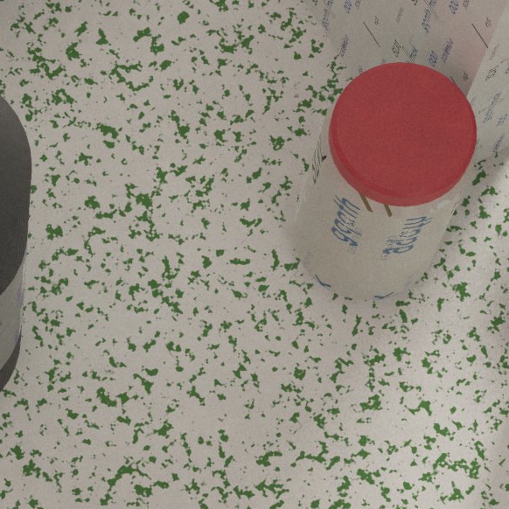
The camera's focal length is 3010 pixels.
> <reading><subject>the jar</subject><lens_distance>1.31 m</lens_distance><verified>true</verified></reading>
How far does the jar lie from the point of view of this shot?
1.31 m
